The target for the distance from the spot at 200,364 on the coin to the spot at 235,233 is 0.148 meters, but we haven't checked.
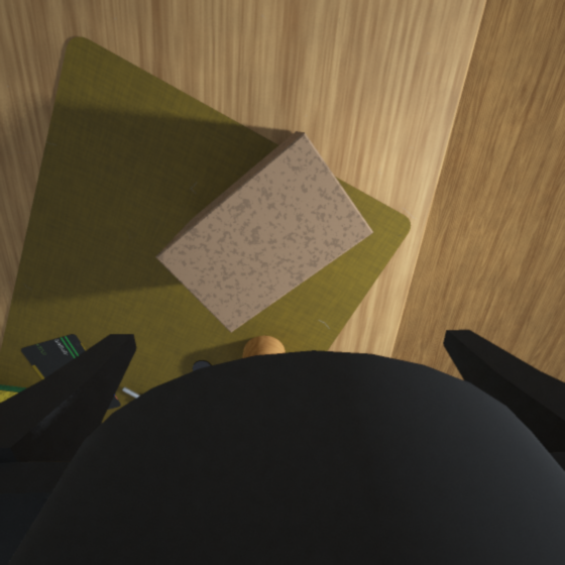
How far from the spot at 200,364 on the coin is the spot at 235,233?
Roughly 0.174 meters in a straight line.

